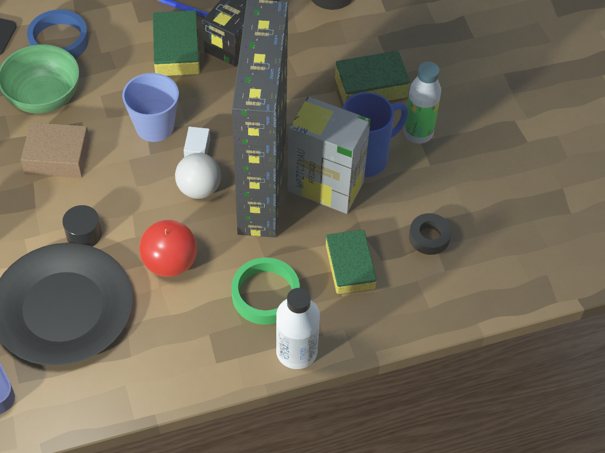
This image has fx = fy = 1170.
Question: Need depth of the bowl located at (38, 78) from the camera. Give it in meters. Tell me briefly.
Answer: 1.83 metres or so.

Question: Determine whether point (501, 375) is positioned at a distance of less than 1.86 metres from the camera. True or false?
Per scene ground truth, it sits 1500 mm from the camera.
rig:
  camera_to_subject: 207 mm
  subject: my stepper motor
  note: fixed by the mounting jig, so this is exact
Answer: True

